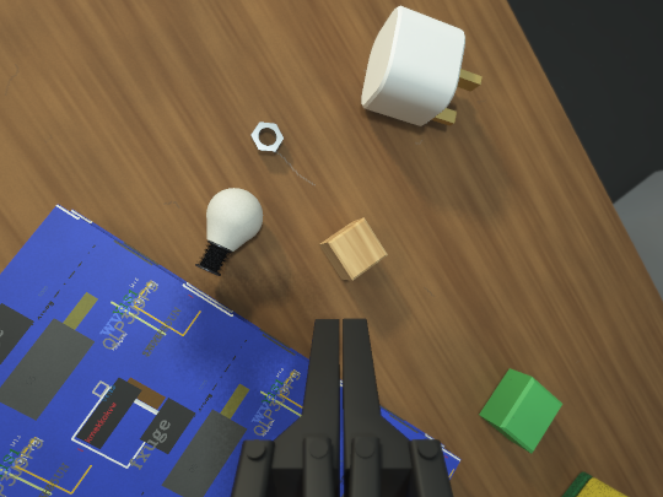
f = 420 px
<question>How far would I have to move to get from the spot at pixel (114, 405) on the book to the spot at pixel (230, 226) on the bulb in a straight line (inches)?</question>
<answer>3.3 inches</answer>
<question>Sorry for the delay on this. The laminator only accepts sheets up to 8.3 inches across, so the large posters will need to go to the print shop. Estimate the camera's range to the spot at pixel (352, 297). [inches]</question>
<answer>8.1 inches</answer>
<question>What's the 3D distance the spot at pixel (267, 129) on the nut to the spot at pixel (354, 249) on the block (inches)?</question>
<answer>2.7 inches</answer>
